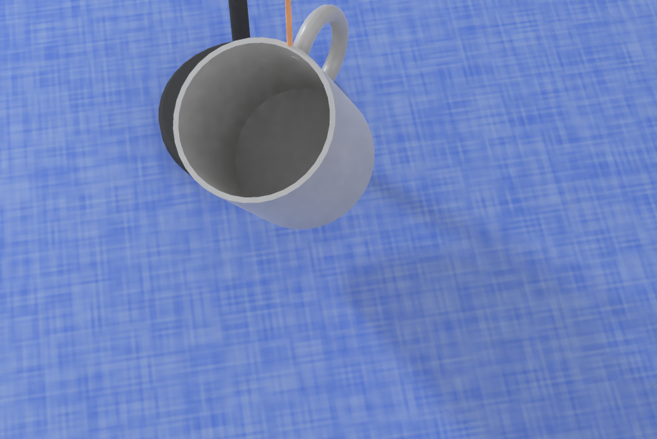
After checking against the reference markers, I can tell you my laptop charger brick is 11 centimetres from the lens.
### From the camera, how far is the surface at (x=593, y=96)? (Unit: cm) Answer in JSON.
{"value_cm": 90.1}

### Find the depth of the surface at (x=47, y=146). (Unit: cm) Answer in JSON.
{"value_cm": 88.1}

